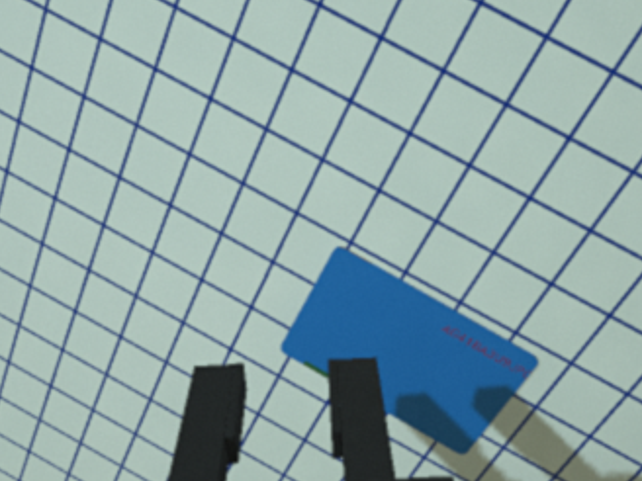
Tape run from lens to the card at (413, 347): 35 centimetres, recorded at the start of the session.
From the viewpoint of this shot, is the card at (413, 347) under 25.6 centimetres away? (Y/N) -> N.
